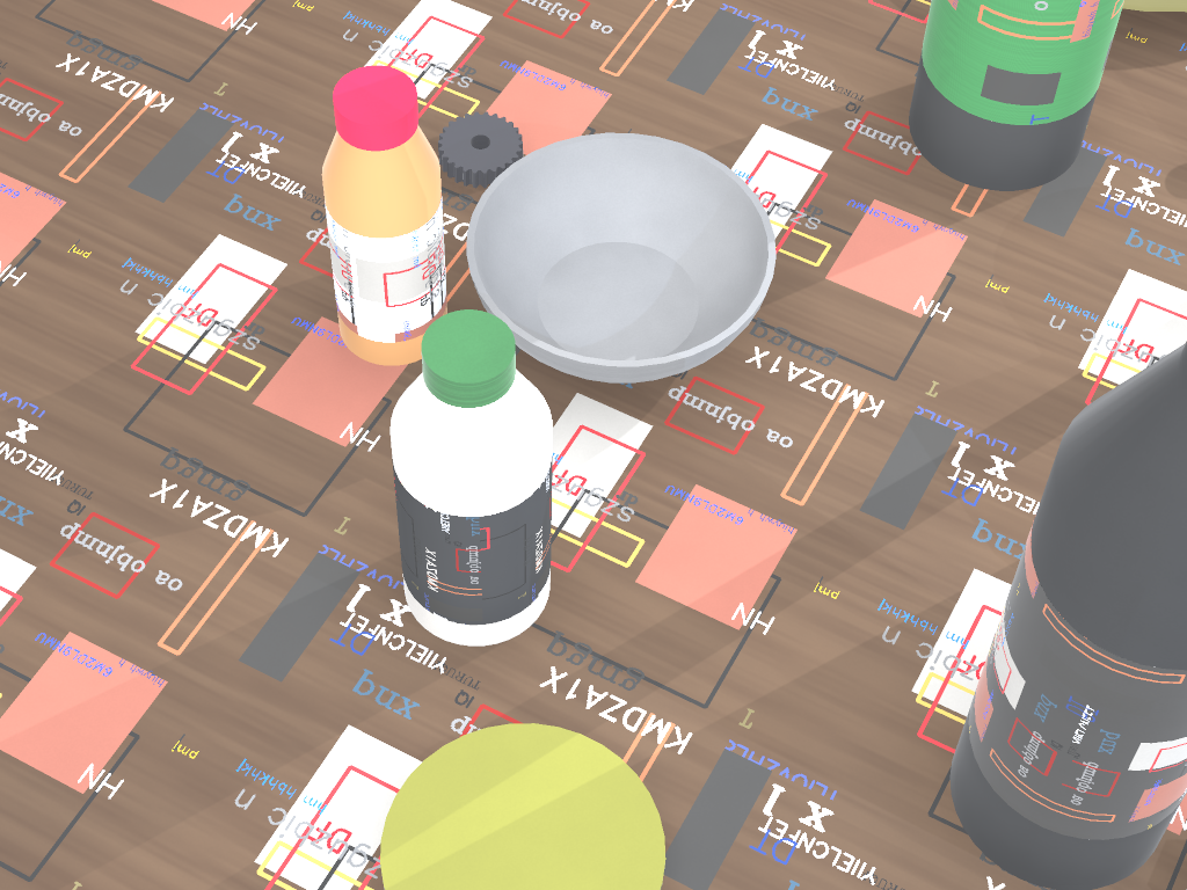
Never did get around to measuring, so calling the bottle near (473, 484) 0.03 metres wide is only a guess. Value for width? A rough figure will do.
0.05 metres
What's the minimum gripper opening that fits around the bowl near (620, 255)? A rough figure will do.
0.12 metres
